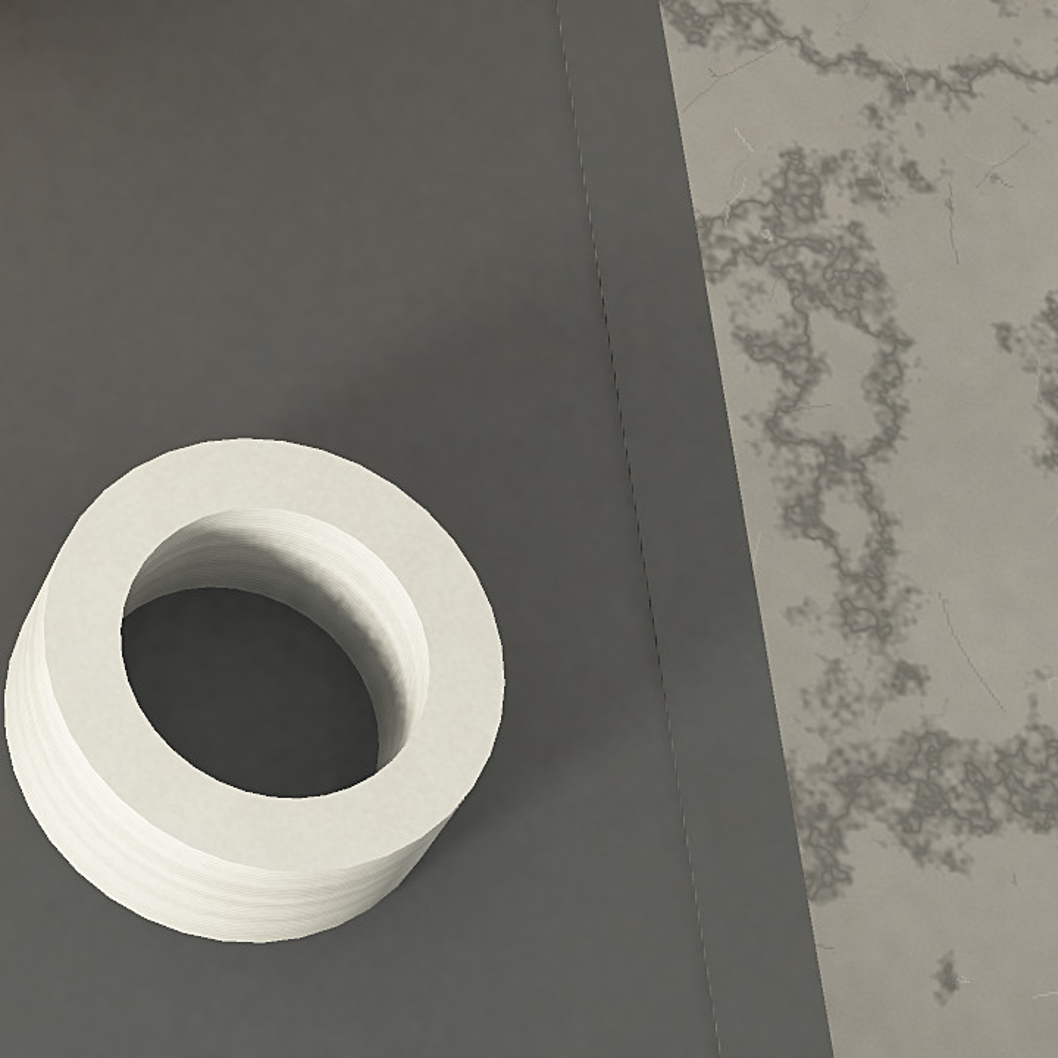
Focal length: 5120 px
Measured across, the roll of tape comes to 4.7 centimeters.
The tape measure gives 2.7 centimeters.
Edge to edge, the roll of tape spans 2.7 centimeters.
